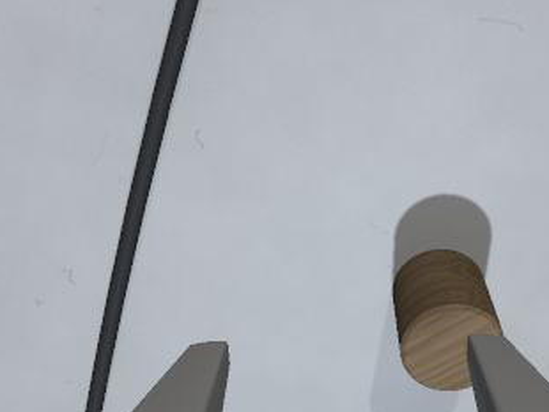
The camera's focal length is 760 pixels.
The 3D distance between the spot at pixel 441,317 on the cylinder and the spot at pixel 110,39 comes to 106 mm.
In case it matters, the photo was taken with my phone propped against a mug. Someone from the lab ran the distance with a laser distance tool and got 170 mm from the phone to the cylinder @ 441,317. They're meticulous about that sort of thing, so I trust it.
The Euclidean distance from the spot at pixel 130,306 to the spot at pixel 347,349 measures 60 mm.
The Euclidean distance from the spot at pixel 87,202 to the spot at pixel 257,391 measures 72 mm.
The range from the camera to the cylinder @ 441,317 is 170 mm.
